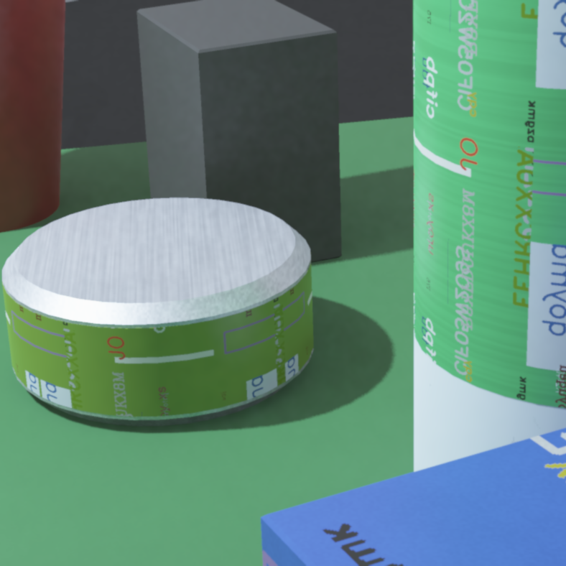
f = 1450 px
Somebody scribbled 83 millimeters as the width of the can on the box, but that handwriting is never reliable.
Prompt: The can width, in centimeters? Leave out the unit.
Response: 8.2

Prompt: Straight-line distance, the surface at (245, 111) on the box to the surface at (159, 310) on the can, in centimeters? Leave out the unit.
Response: 10.4

